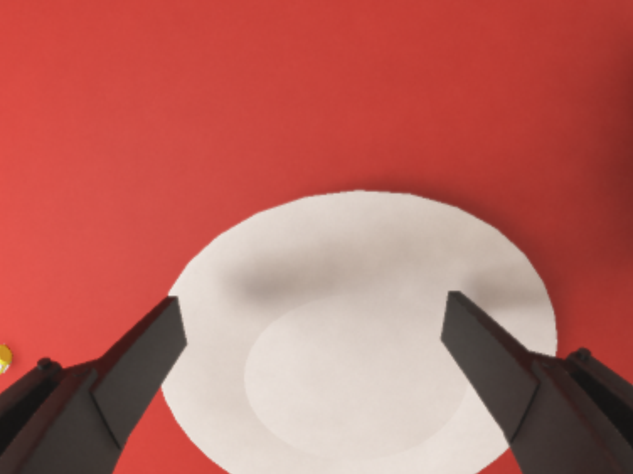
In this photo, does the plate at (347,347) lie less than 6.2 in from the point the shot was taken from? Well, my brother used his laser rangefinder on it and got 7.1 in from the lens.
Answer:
nope
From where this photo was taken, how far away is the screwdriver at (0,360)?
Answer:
8.8 in.
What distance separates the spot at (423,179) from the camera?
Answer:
That's 6.2 in.
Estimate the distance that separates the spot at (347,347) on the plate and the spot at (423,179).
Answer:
4.3 in
